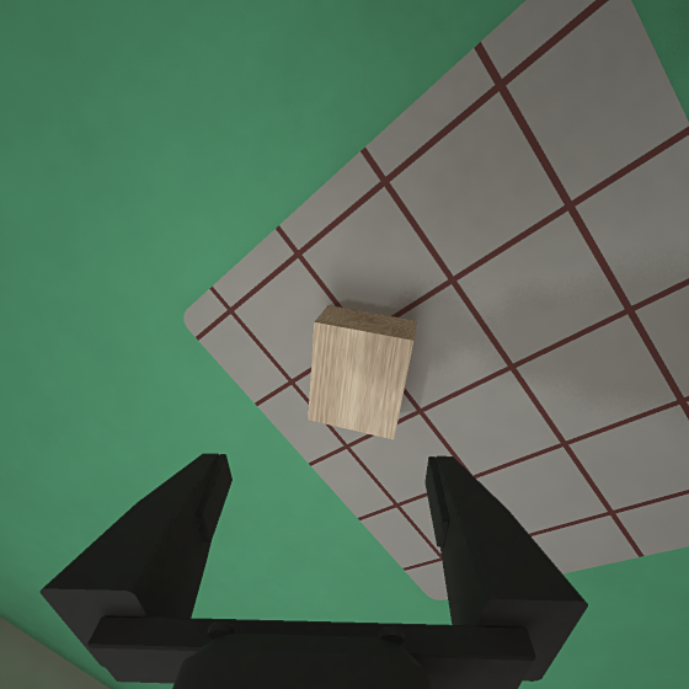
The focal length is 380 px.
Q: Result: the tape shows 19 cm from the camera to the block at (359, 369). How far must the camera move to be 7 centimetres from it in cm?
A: 12 centimetres
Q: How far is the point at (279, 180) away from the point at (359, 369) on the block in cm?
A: 10.2 centimetres
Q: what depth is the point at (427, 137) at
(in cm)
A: 16.2 centimetres
